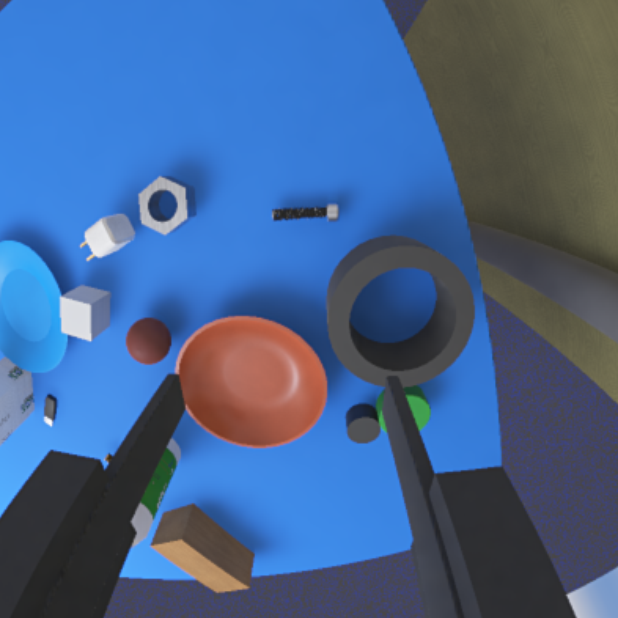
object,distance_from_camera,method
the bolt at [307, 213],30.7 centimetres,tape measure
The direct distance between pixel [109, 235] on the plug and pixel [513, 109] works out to 83.8 centimetres.
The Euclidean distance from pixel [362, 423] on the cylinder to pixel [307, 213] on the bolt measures 22.4 centimetres.
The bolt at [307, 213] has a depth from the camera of 30.7 centimetres.
